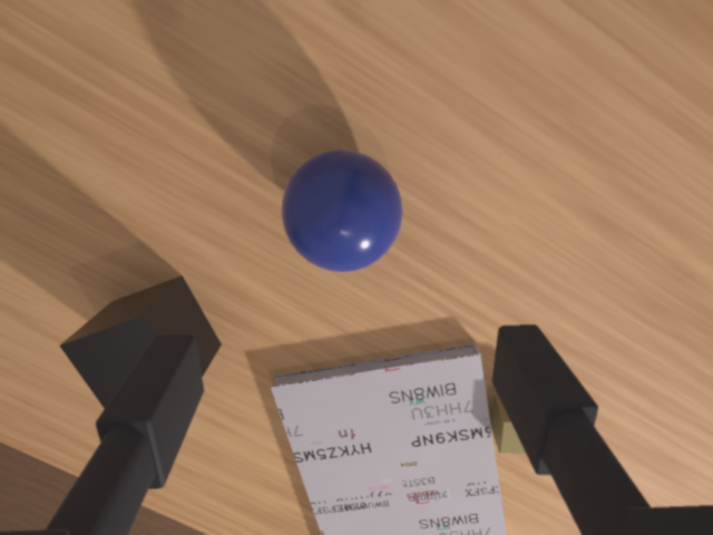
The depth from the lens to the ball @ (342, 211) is 0.203 metres.
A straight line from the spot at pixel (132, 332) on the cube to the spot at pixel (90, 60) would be 0.14 metres long.
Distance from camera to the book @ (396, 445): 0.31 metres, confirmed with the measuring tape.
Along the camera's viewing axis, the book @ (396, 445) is 0.31 metres out.
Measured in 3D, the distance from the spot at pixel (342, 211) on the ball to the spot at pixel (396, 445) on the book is 0.18 metres.
